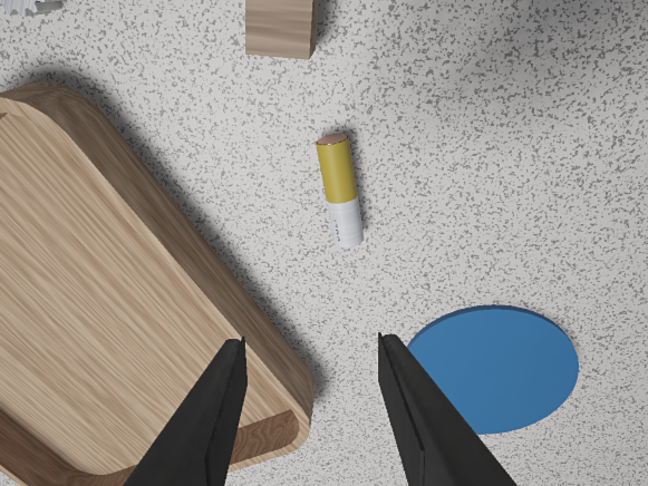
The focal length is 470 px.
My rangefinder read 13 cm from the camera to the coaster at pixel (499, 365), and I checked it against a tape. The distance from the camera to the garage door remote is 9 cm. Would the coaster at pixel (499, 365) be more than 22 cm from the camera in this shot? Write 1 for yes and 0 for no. 0
